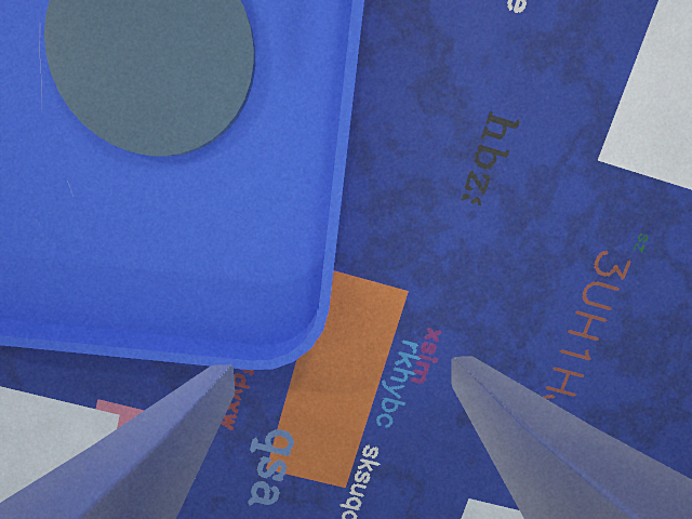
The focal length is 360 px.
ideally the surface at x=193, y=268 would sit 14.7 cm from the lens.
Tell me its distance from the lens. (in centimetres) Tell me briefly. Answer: The depth at the surface at x=193, y=268 is 17.6 cm.
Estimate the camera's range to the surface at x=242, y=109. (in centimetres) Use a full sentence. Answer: The z-distance from the camera to the surface at x=242, y=109 is 16.5 cm.
